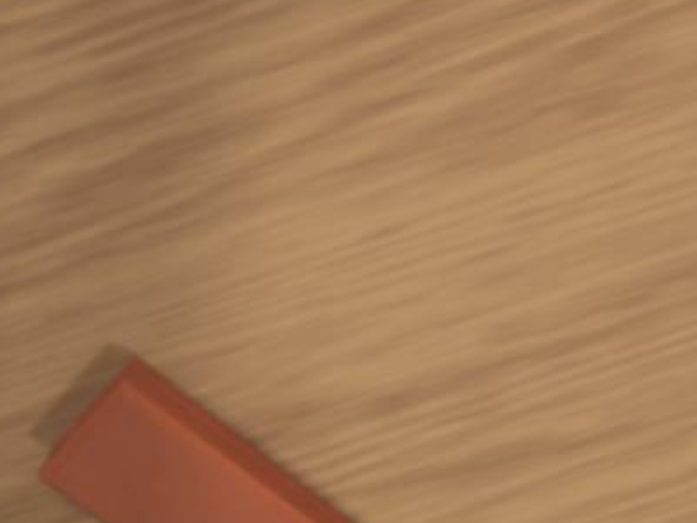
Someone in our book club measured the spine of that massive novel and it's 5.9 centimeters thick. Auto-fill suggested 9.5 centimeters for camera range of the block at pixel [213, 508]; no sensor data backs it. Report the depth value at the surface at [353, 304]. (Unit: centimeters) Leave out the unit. 10.6
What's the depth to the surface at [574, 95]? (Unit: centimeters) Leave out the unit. 10.3
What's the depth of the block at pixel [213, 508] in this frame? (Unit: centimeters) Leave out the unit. 9.9
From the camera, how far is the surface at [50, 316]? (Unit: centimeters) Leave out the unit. 10.2
